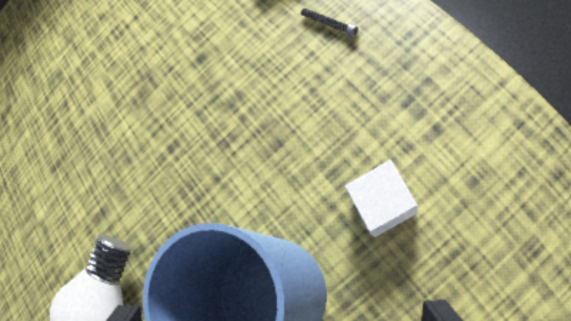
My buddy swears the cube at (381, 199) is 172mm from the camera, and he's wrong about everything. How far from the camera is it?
Measured from the camera, the cube at (381, 199) is 217mm away.

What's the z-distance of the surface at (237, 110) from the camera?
Seen from the camera, the surface at (237, 110) lies at a depth of 289mm.

